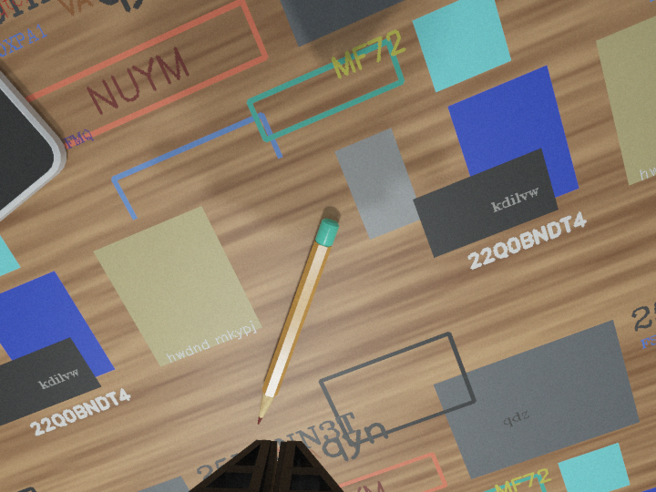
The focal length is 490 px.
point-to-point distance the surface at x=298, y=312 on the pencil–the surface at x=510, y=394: 4.6 inches
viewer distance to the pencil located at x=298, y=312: 8.8 inches
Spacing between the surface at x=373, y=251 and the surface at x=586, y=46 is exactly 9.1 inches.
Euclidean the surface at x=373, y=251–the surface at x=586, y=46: 9.1 inches
